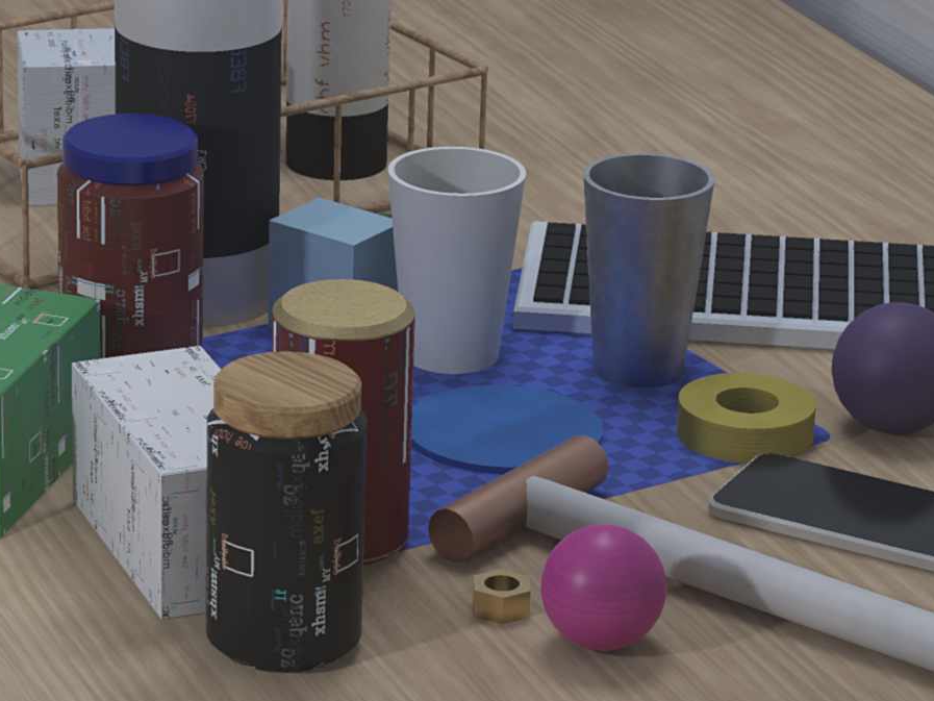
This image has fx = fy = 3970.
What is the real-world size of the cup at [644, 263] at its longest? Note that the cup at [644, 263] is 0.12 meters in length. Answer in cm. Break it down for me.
Real span ~ 12.0 cm, as given
Answer: 12.0 cm
